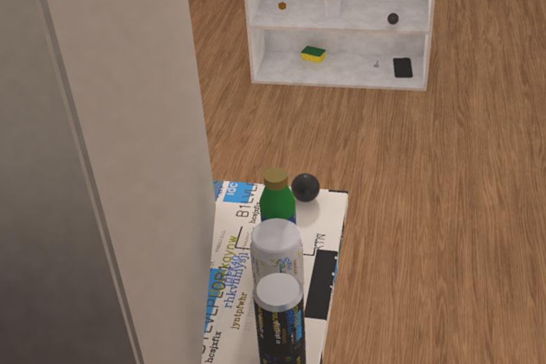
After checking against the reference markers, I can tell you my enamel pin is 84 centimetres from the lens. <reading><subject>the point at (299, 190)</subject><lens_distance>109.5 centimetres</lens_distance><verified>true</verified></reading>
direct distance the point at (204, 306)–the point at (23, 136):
55.6 centimetres
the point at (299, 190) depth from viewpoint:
109.5 centimetres
